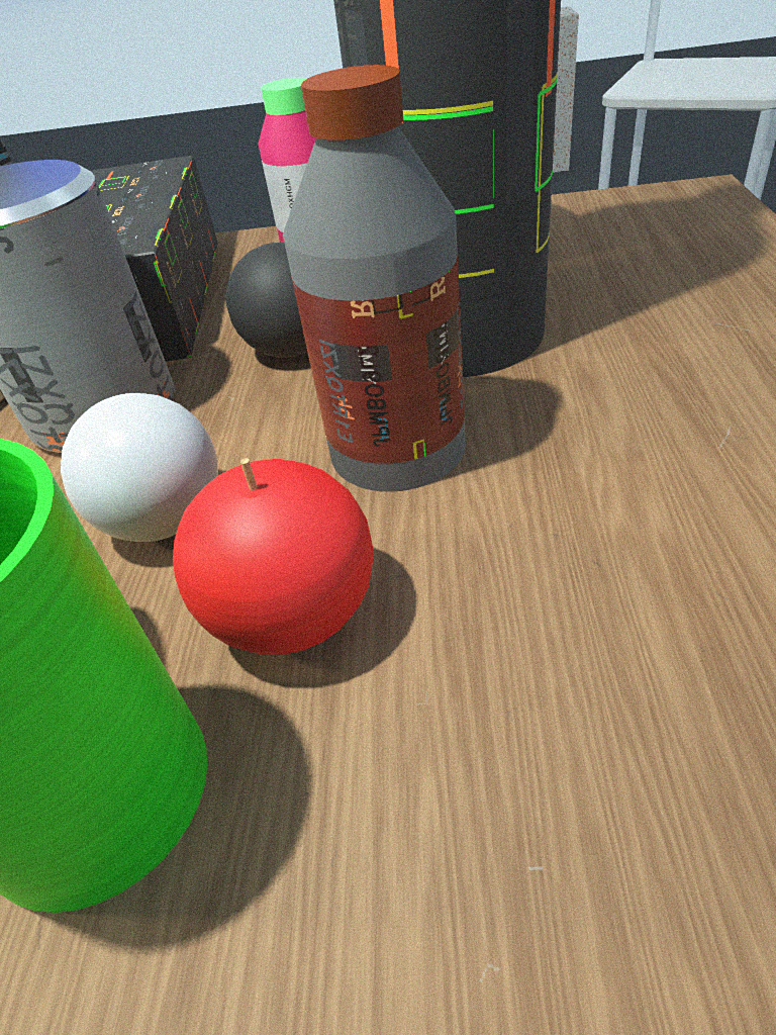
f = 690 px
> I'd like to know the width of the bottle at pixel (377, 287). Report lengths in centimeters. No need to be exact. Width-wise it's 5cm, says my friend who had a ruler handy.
5cm, going by the figure you gave.
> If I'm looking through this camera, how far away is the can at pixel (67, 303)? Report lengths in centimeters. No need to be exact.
Depth: 24cm.
